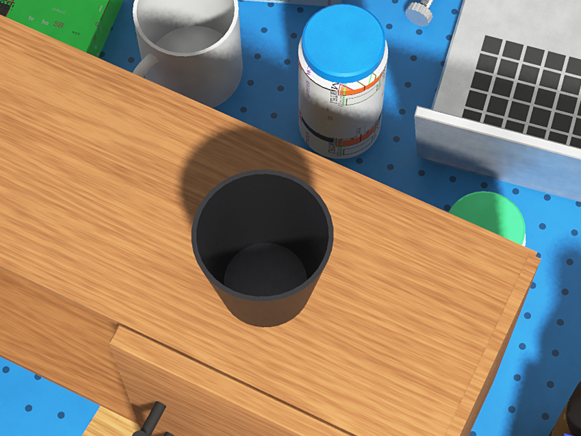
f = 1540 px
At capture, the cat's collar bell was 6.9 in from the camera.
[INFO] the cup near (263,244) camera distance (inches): 39.6
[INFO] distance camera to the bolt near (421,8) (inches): 53.7
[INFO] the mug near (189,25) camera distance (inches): 54.4
